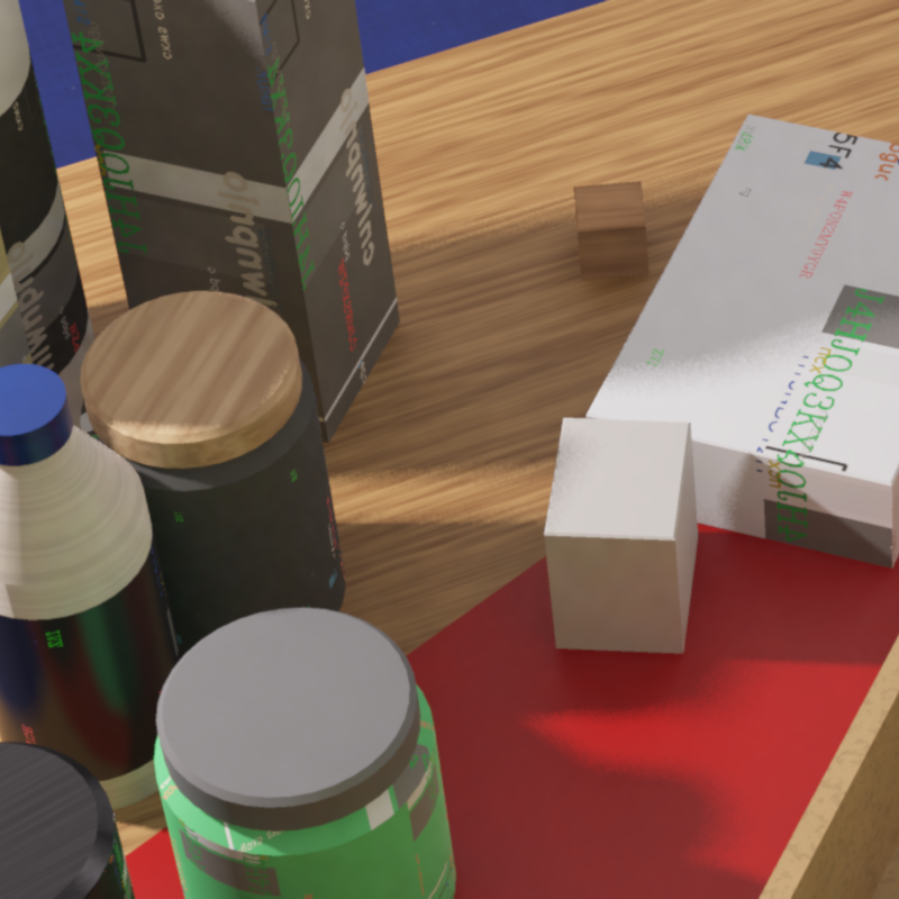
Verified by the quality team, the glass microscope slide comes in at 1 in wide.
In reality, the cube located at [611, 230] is 1 in wide.
